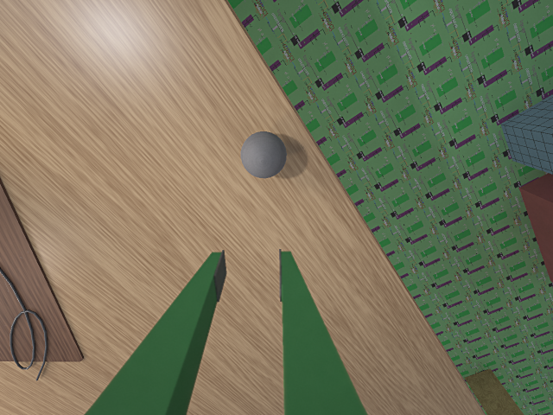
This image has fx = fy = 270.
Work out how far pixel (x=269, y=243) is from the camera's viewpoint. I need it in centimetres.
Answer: around 31.6 centimetres
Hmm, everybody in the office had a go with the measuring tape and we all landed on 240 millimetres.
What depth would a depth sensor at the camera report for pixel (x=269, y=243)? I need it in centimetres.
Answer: 24 centimetres
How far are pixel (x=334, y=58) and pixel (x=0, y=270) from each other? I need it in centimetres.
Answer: around 81.3 centimetres
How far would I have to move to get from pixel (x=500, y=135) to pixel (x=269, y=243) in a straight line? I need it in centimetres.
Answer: around 95.9 centimetres
